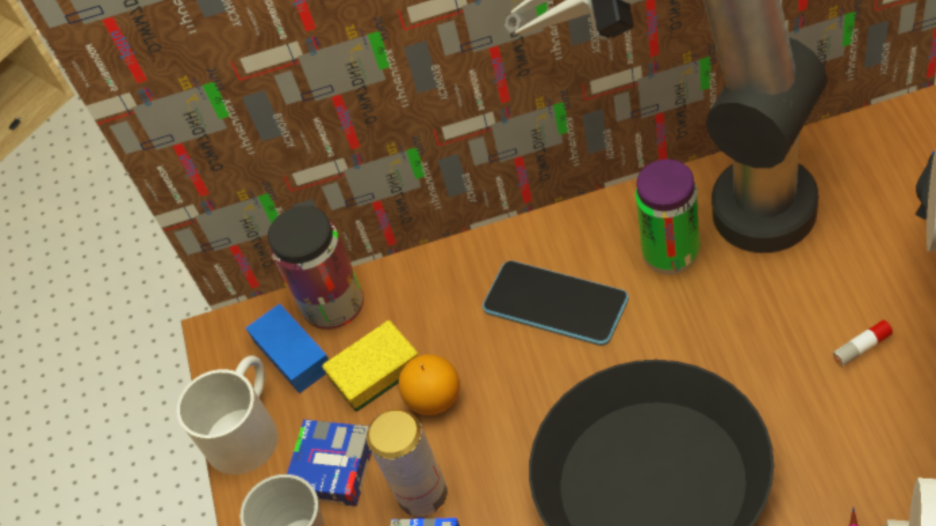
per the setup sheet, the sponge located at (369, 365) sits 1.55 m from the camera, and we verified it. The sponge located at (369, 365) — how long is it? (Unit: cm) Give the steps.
Depth = 155.0 cm, as given
Endpoints: (338, 389), (408, 341)
Size in the image = sqrt((408 - 338)**2 + (389 - 341)**2) = 85 px
Focal length ~ 1320 px
True size = depth * size in the image / focal length = 155.0 * 85 / 1320 = 10.0 cm
